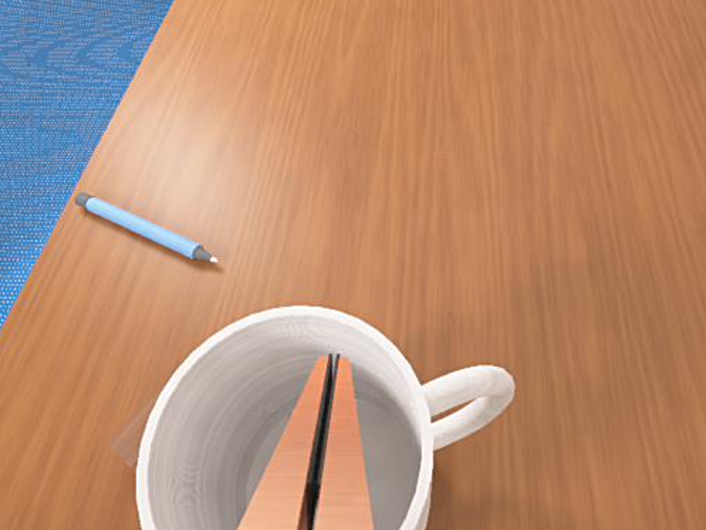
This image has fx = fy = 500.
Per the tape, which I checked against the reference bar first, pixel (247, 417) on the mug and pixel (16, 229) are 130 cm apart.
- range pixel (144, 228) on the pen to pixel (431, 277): 14.2 cm
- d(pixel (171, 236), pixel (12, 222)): 123 cm
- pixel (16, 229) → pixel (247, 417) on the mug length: 130 cm
